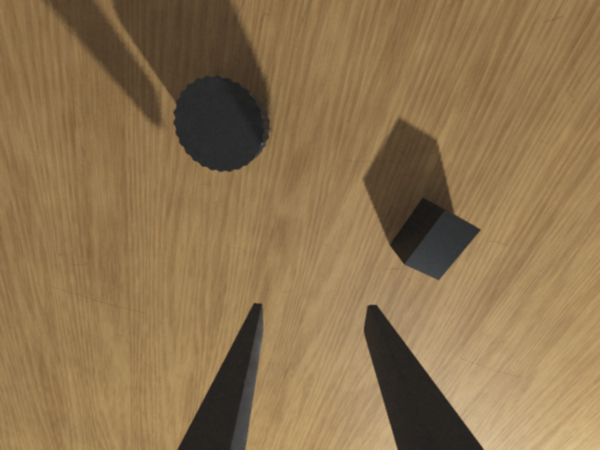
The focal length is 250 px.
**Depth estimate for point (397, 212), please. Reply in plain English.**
Along the camera's viewing axis, point (397, 212) is 14.8 centimeters out.

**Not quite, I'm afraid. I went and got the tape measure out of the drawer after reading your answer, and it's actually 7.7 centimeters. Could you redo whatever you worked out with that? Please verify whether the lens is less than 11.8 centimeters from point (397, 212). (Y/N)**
Y

